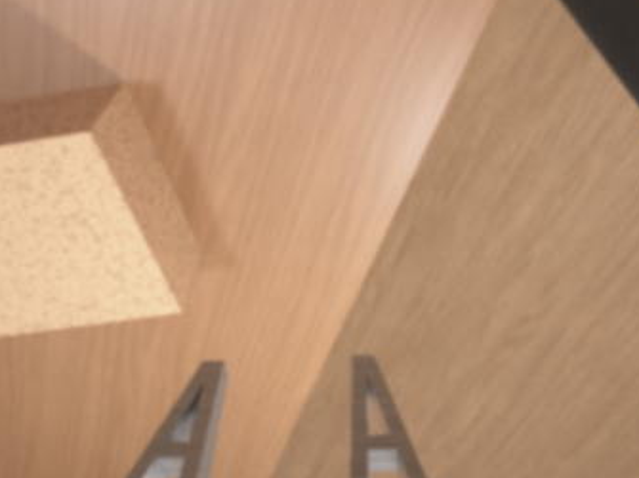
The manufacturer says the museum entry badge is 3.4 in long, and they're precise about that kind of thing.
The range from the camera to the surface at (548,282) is 62.8 in.
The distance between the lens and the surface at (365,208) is 18.8 in.
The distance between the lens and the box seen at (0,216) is 16.4 in.
